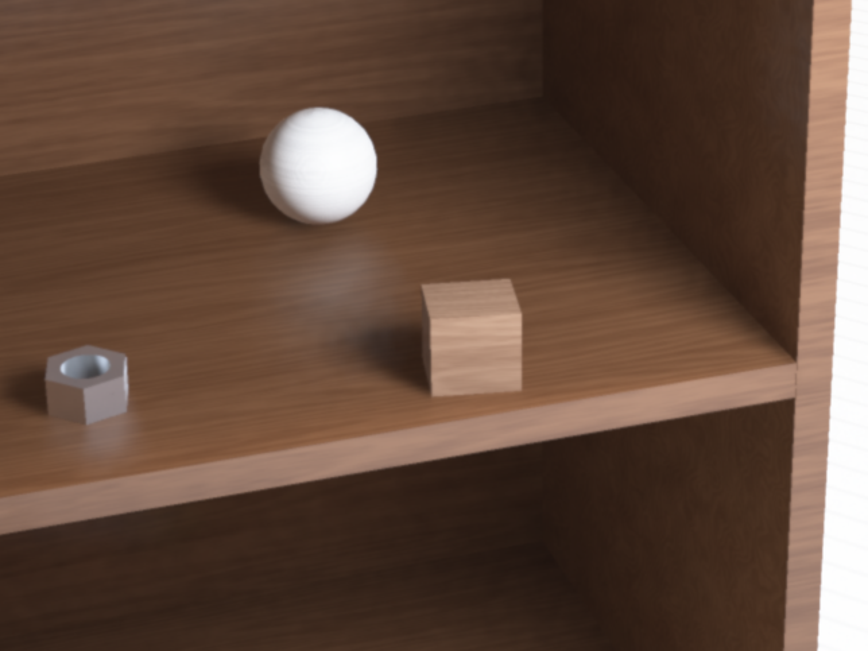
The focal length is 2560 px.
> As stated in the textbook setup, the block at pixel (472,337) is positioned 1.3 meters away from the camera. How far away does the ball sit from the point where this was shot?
roughly 1.464 meters
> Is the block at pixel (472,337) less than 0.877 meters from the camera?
nope
